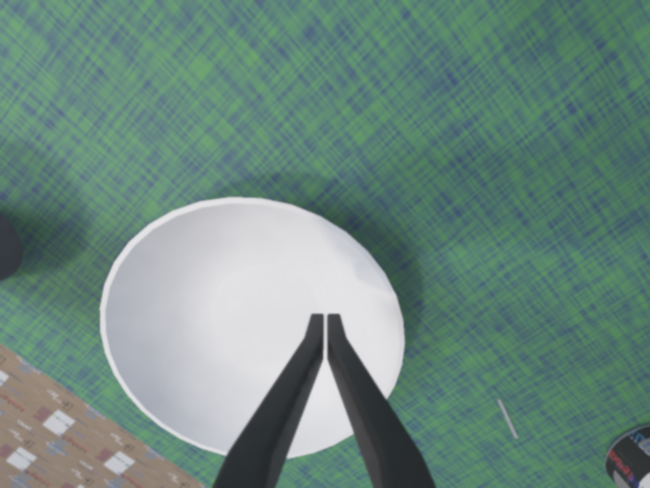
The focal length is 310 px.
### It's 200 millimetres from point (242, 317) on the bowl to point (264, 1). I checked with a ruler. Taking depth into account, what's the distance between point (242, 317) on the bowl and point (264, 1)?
200 millimetres

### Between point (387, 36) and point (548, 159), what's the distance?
125 millimetres

